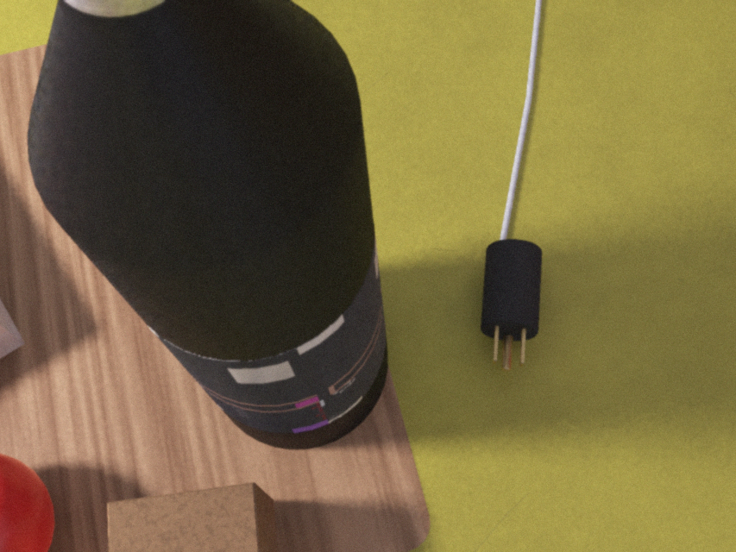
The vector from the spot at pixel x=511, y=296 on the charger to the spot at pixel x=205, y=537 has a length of 17.5 cm.
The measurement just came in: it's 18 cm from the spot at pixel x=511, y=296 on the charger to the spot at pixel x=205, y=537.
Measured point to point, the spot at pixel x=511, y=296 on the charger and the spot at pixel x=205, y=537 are 18 cm apart.
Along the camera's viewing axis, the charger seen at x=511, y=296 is 44.6 cm out.
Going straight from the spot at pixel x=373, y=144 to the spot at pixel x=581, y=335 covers 15.6 cm.
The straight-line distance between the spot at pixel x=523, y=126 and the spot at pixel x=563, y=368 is 13.9 cm.
